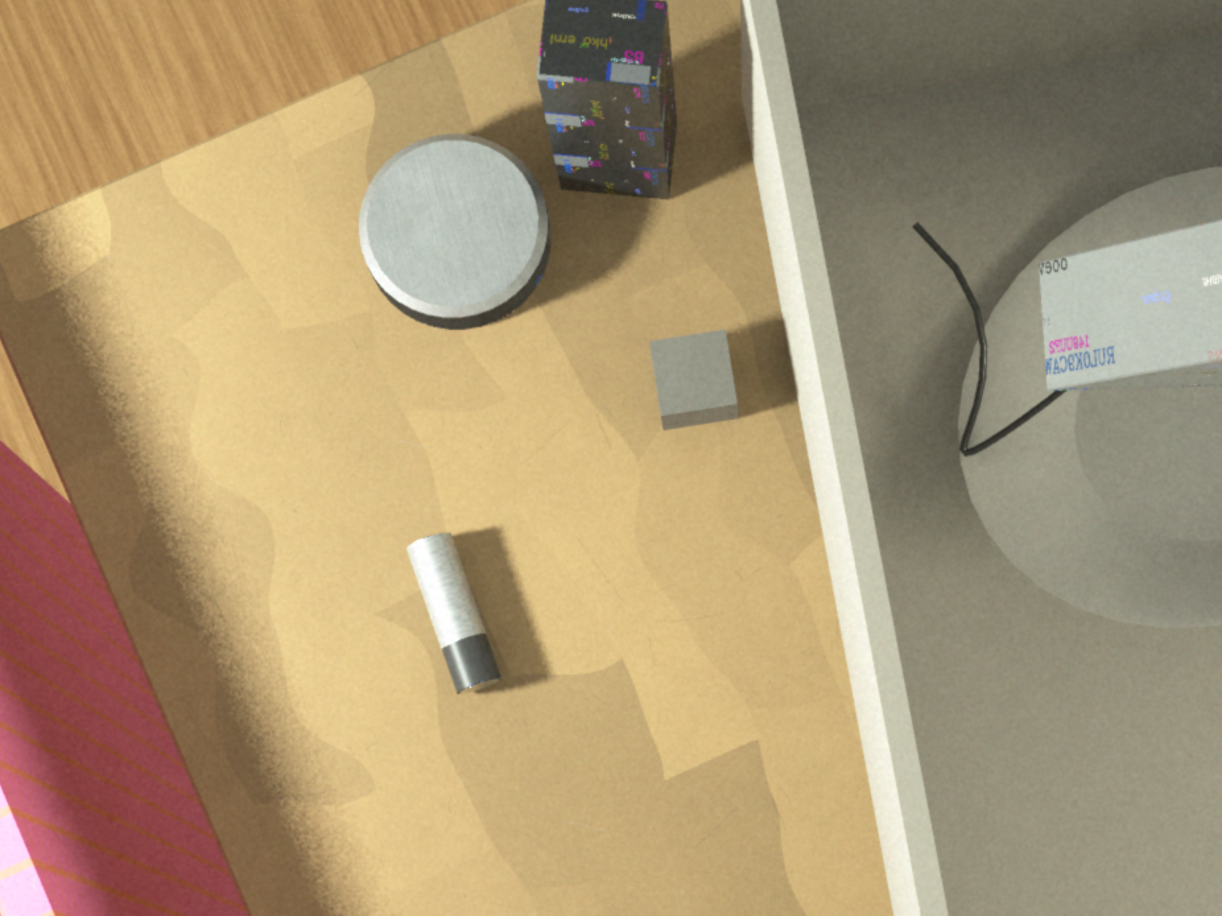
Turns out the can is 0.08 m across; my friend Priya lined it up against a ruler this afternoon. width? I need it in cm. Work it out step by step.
Real span = 8.0 cm (as stated)
So the width is 8.0 cm.
